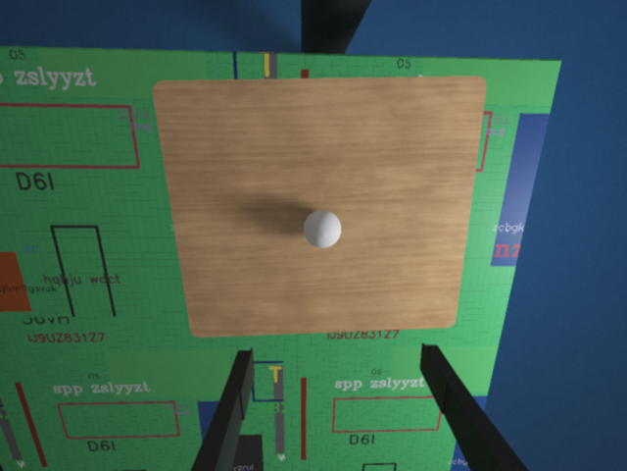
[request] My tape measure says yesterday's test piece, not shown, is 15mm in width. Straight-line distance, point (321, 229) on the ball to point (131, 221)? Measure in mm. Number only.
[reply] 209
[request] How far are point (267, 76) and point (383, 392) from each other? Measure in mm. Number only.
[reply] 410
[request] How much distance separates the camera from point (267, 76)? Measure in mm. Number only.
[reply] 302
